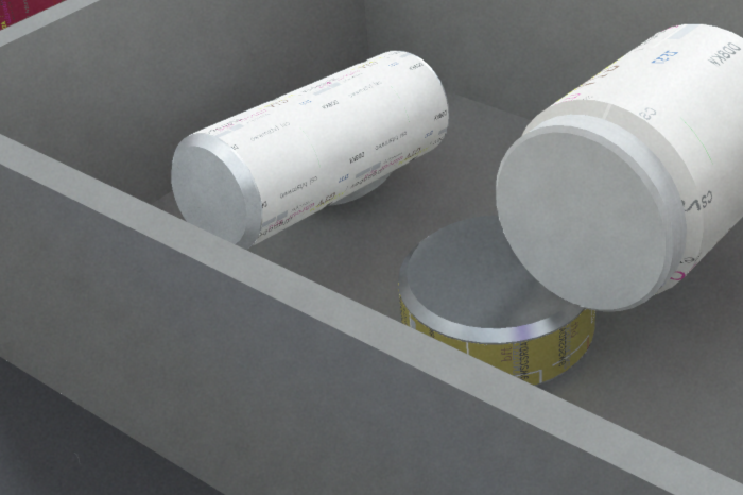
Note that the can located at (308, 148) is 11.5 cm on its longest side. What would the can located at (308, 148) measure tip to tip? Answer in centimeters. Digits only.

11.5

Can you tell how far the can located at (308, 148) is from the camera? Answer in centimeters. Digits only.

42.8

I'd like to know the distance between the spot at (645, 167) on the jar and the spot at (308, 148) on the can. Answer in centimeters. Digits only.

12.9

